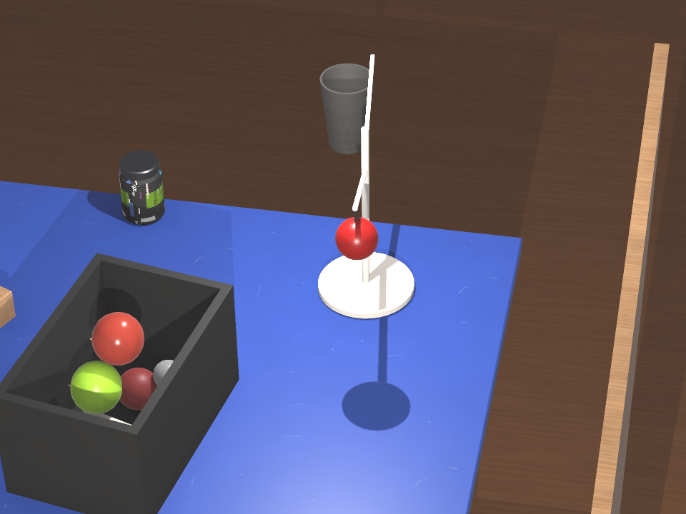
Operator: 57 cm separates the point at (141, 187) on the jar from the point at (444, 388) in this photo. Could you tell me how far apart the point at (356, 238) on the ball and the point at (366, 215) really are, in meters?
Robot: 0.22
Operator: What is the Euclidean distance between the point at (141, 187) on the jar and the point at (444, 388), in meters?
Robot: 0.57
